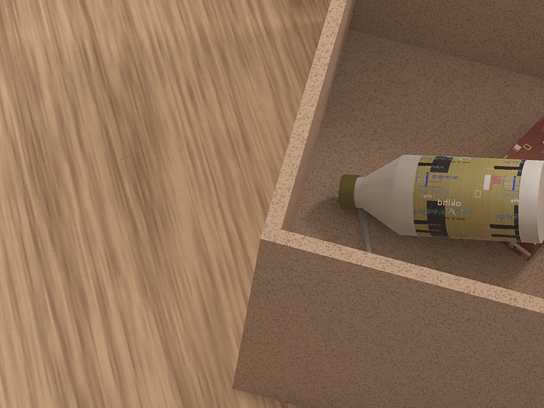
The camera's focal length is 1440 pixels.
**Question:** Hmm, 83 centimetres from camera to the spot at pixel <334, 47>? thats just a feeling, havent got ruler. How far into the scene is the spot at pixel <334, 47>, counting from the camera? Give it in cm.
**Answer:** 107.7

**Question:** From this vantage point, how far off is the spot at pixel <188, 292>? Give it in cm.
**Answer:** 117.4

